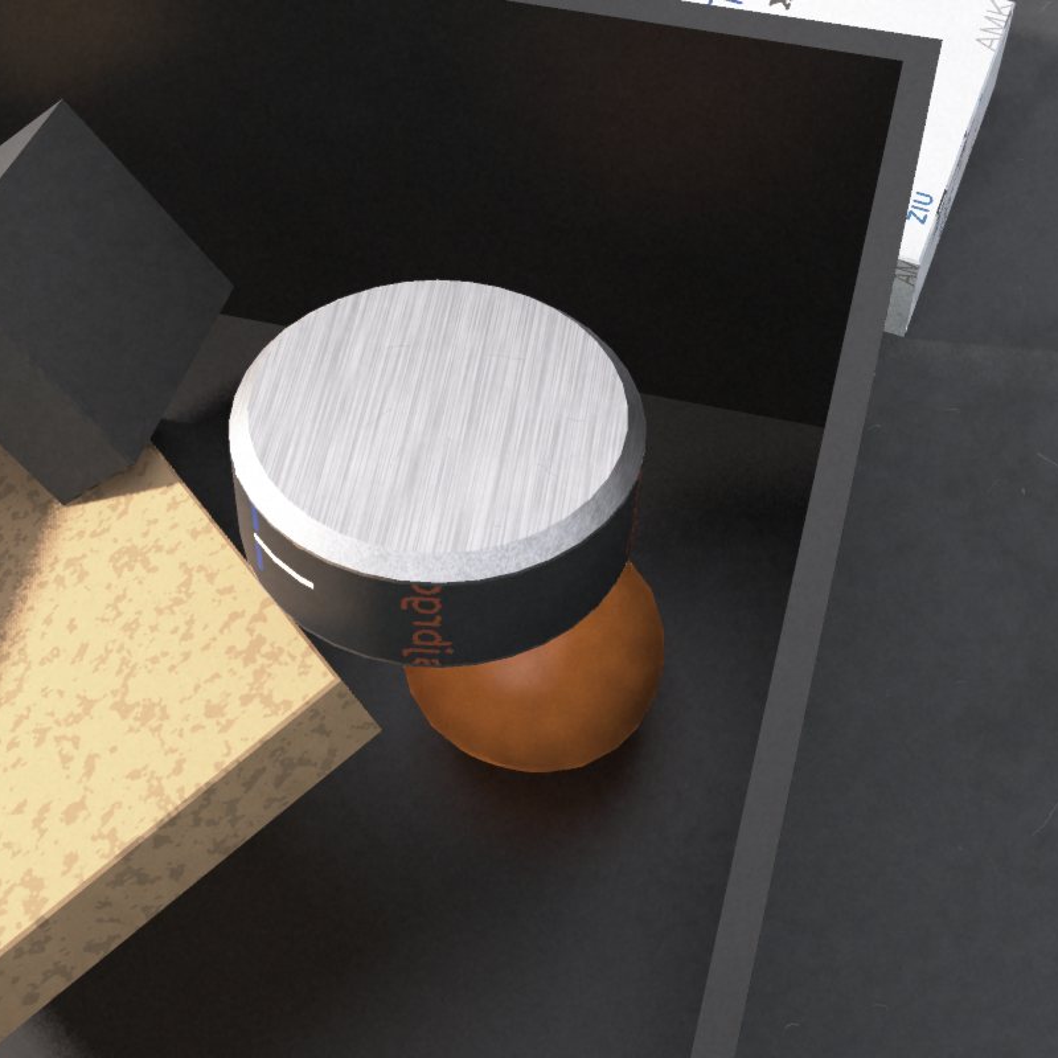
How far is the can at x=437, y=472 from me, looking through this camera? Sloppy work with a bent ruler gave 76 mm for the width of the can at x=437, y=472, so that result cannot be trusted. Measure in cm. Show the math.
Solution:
Actual size ≈ 8.1 cm
Edges: (233, 474), (642, 474)
Size in the image = 642 − 233 = 409 px
Focal length ≈ 1890 px
Depth = focal length × actual size / size in the image = 1890 × 8.1 / 409 = 37.4 cm
